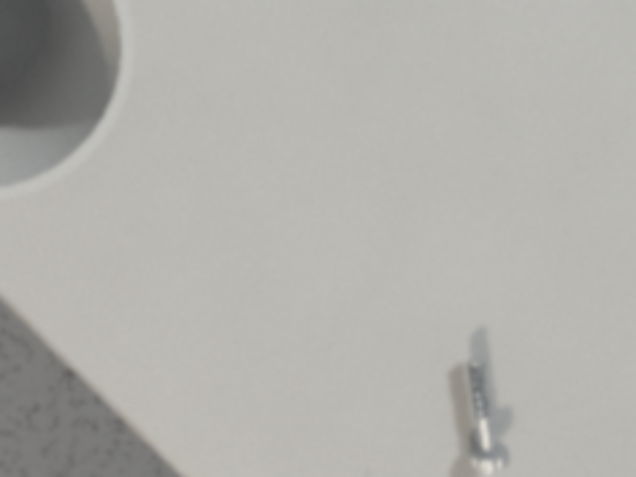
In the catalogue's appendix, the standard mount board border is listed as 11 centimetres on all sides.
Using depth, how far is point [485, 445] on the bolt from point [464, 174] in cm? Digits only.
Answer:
10
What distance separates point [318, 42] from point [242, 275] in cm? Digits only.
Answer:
8
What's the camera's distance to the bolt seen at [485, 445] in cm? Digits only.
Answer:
39
